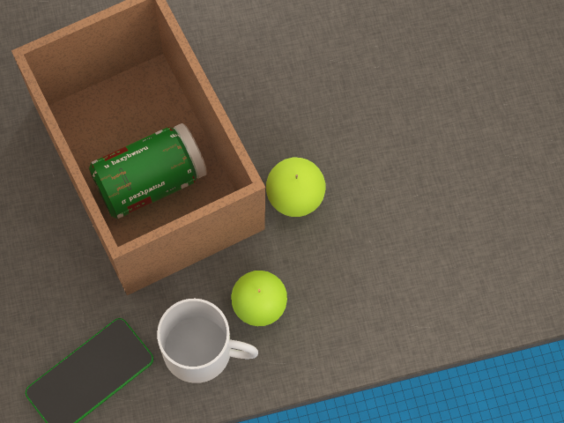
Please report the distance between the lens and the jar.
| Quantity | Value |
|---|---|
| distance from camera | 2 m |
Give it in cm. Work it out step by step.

Distance ≈ 200.0 cm (from the question)
Answer: 200.0 cm
